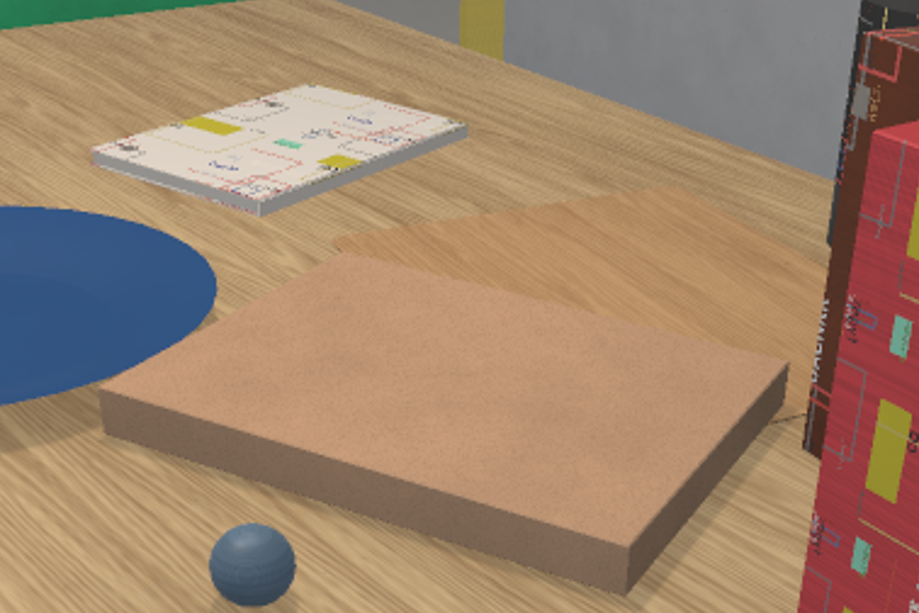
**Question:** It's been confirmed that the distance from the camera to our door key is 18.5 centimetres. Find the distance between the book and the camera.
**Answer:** Somewhere near 96.9 centimetres.

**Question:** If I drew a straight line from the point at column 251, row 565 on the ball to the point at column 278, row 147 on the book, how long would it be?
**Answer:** Around 52.7 centimetres, point to point.

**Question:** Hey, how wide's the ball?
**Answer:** That'd be about 3 centimetres.

